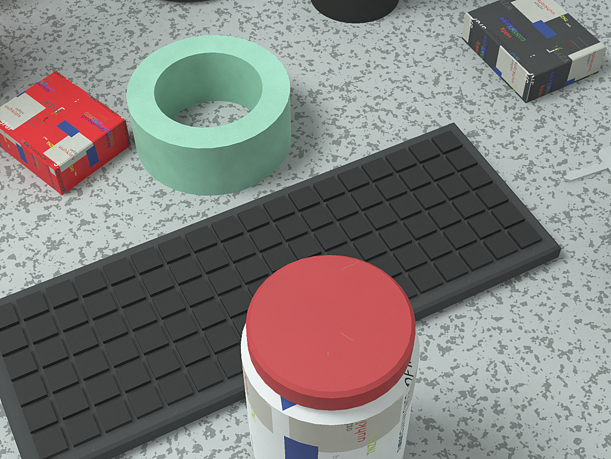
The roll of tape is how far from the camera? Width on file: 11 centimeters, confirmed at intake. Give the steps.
Actual span ≈ 11.0 cm (as stated)
Edge pixels: (130, 118), (290, 112)
Span in the image = √((290 - 130)² + (118 - 112)²) = 160 px
Focal length ≈ 970 px
Distance from the camera = focal length · actual span / span in the image = 970 · 11.0 / 160 = 66.7 cm
